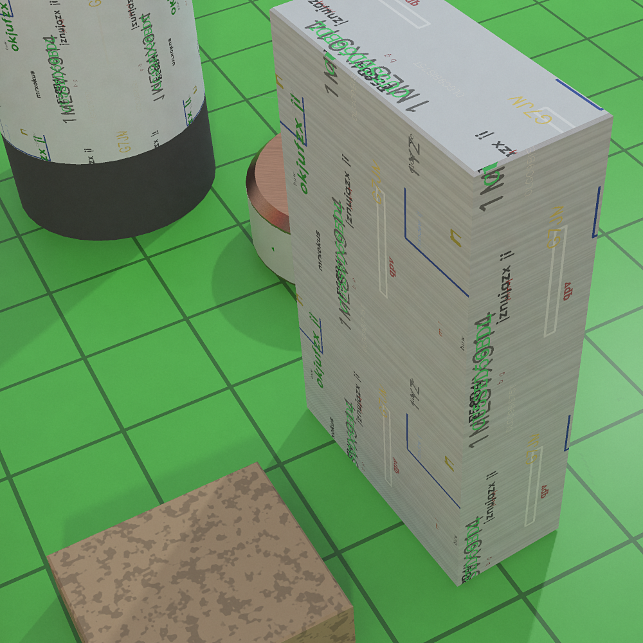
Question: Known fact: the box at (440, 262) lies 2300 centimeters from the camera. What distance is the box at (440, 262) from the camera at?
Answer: It looks closer to 29.6 centimeters, so I'd double-check that 2300 centimeters.

